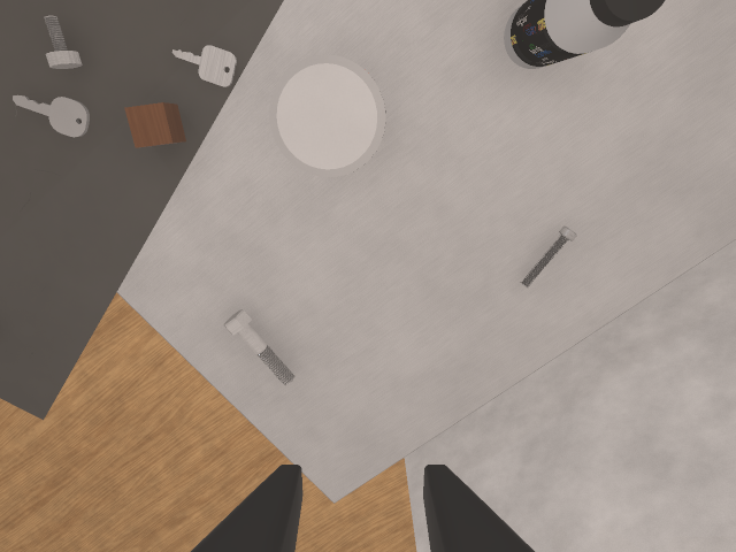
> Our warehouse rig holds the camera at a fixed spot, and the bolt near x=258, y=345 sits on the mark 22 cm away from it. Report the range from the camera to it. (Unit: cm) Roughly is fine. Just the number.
22
